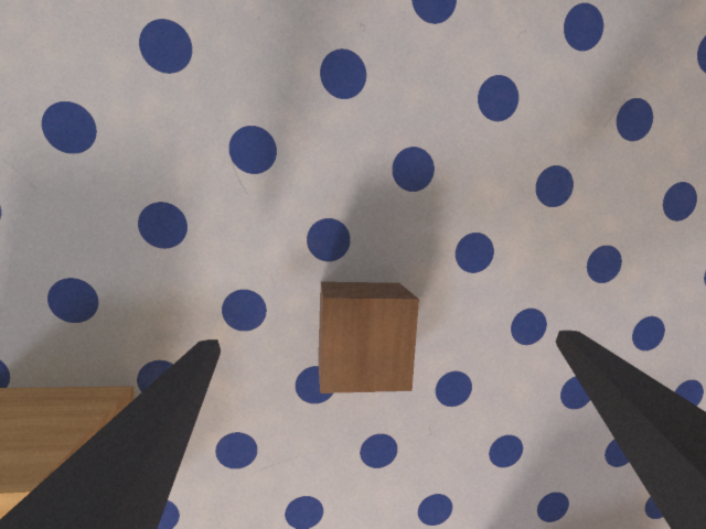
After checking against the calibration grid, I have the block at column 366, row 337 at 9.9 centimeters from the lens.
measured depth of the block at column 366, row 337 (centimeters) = 9.9
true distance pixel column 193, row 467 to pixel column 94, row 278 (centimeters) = 7.3
